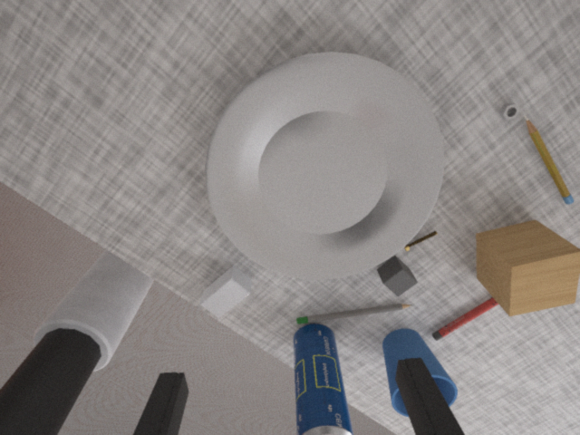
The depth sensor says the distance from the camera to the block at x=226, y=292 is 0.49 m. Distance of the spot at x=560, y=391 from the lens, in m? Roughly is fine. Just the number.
0.67
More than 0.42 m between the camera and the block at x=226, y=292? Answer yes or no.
yes
